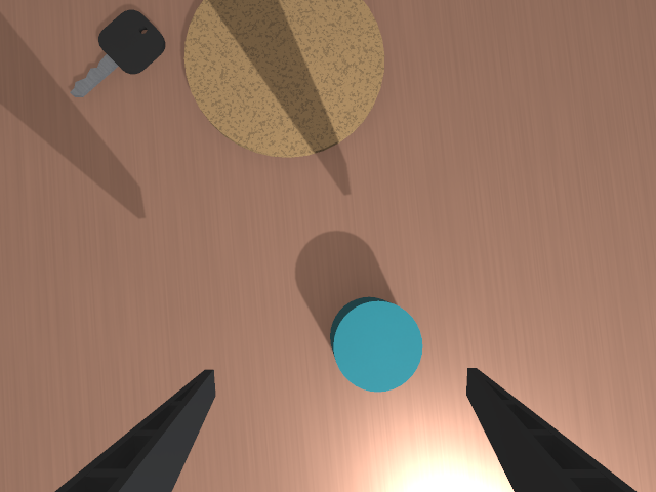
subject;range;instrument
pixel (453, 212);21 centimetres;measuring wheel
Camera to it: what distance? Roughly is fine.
21 centimetres
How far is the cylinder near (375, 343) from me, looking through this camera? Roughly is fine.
18 centimetres
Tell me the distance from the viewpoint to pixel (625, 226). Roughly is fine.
21 centimetres
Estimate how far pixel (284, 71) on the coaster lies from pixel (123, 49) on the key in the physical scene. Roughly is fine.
8 centimetres
